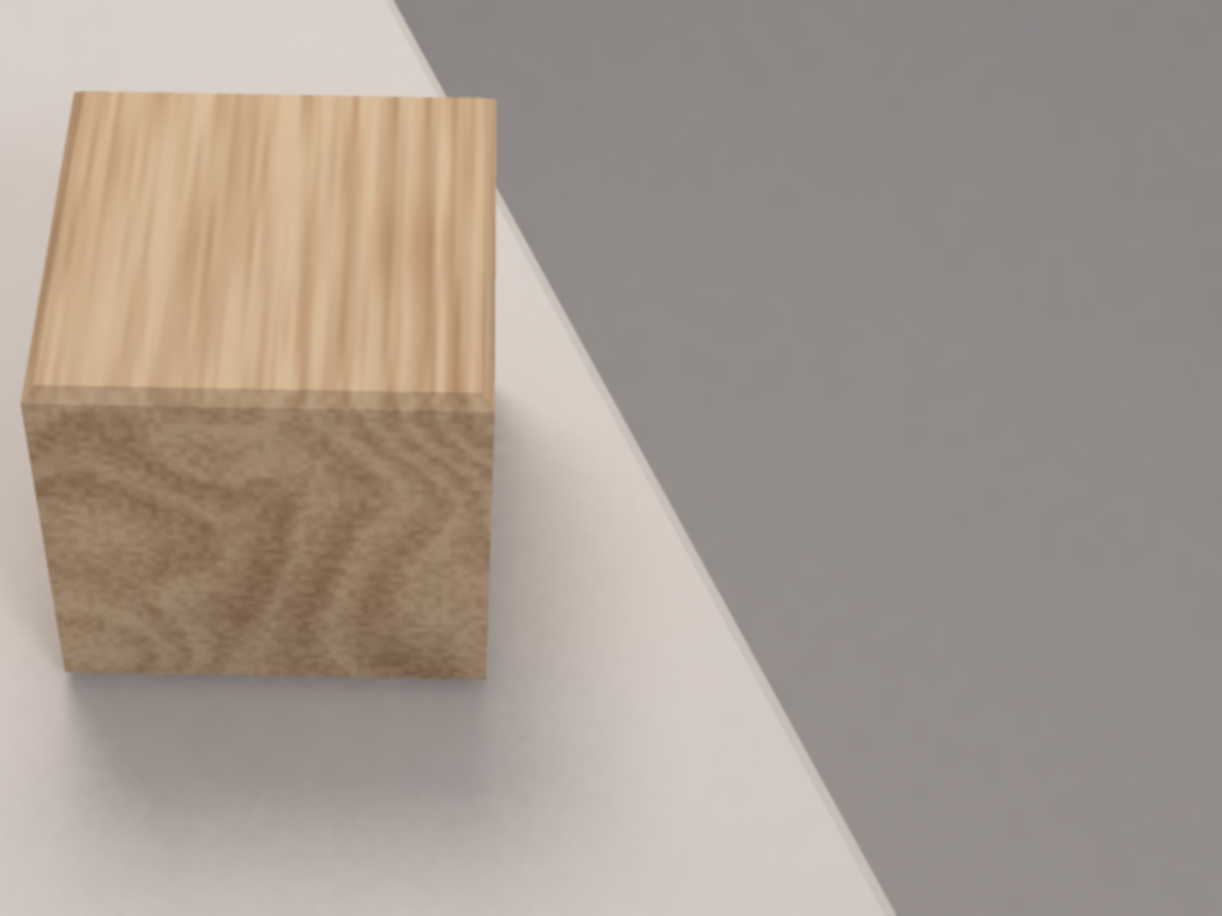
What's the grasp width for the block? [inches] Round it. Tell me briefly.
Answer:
About 2 inches.
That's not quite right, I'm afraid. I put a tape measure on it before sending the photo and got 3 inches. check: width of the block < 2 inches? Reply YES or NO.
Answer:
NO
